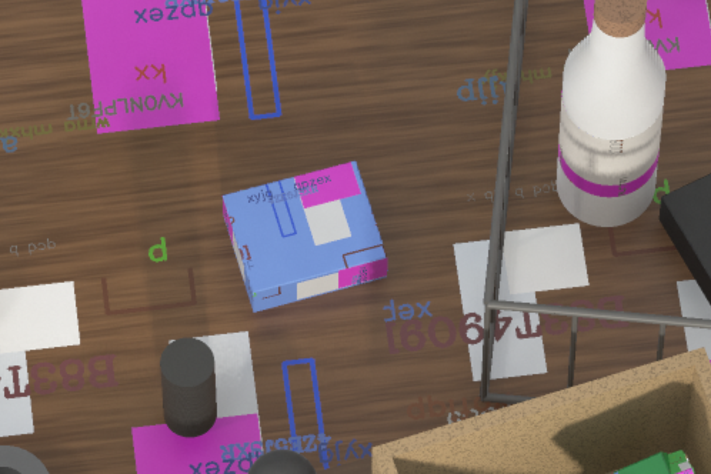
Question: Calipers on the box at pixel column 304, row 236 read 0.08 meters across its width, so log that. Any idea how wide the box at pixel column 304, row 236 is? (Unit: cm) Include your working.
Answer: Actual size ≈ 8.0 cm (given)
No estimate is needed, so the answer is 8.0 cm.
